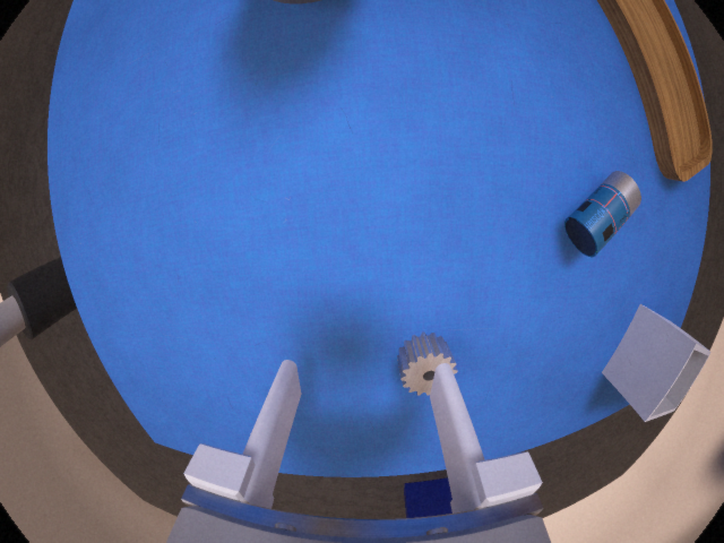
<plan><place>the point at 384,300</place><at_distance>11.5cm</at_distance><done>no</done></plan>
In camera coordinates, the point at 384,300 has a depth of 13.5cm.
